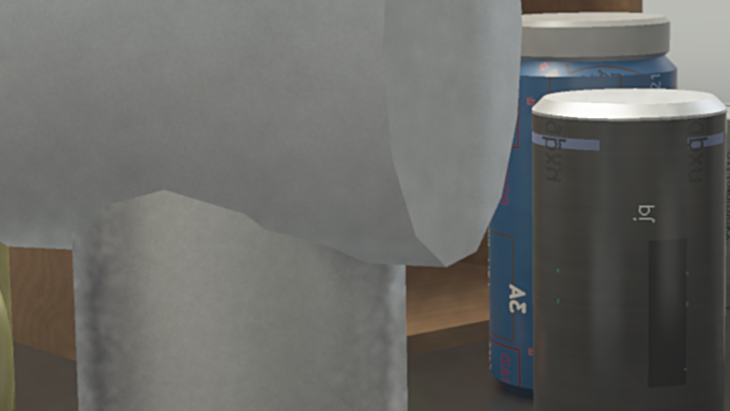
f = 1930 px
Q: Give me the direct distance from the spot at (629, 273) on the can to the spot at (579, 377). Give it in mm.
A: Approx. 40 mm.
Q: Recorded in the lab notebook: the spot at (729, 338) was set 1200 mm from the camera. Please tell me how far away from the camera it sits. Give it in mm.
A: 1200 mm.
